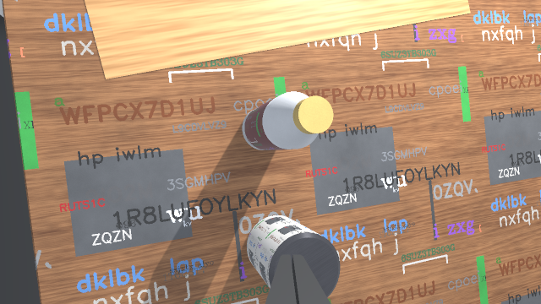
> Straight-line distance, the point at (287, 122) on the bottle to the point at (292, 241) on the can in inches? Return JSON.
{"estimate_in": 4.6}
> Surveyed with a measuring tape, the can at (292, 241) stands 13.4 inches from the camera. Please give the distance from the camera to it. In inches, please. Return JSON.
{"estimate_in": 13.4}
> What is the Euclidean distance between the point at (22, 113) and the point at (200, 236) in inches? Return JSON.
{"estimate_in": 9.2}
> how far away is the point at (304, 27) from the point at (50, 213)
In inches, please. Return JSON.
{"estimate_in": 14.5}
